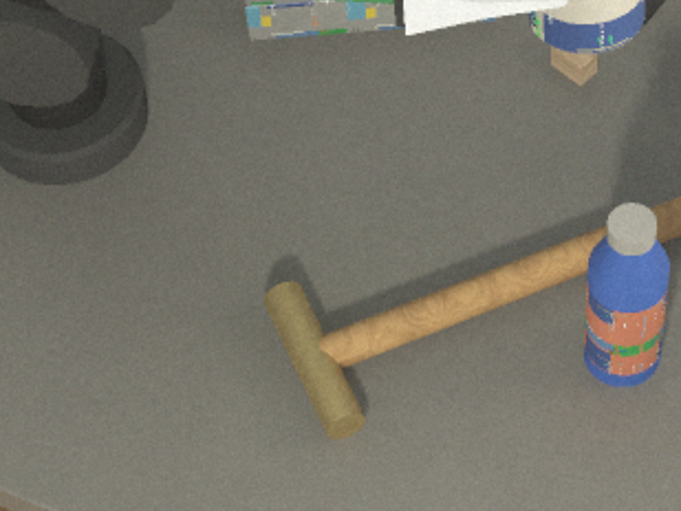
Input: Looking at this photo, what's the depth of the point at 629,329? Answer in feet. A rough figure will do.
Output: 5 ft
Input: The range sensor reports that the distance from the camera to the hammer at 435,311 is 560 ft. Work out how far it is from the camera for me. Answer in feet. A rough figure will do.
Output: I think there's been a mix-up: it looks like 5 ft, not 560 ft.
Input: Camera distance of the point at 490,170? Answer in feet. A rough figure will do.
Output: 5 ft
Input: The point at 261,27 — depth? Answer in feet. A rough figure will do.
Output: 5 ft
